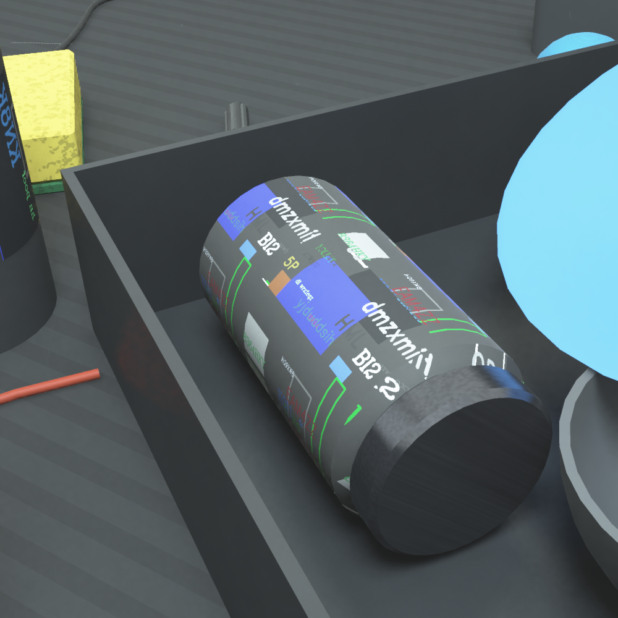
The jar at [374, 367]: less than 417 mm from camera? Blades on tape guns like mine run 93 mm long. Yes
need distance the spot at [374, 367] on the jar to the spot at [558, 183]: 137 mm
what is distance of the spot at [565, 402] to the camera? 291 mm
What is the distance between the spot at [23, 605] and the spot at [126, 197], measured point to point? 156 mm
